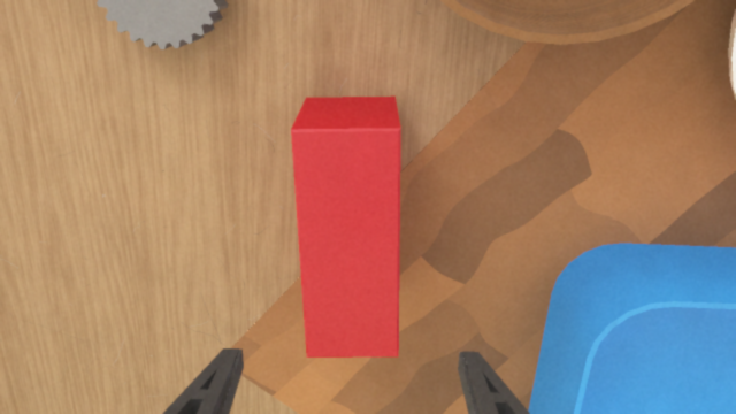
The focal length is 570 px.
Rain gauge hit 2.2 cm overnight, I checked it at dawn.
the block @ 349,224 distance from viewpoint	21.5 cm.
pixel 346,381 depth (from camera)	31.1 cm.
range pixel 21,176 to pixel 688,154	30.6 cm.
